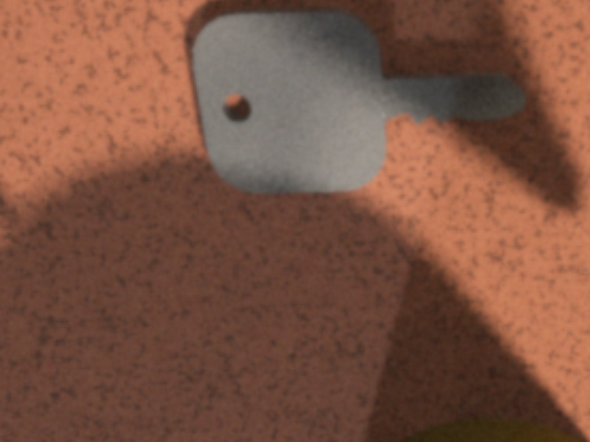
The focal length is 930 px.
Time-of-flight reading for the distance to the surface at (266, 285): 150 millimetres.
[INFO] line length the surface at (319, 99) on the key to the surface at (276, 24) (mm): 11
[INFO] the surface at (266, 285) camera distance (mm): 150
